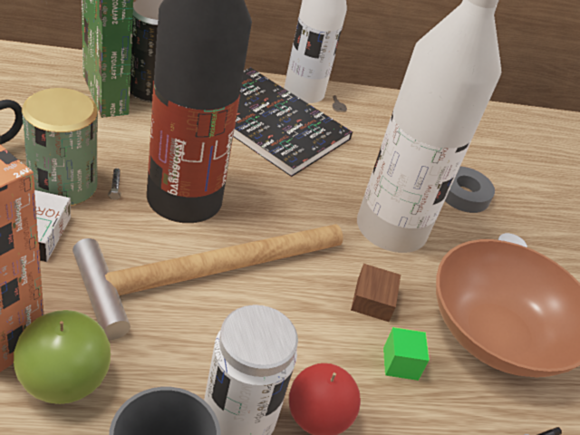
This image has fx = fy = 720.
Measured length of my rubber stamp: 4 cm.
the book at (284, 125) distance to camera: 95 cm
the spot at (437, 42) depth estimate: 68 cm
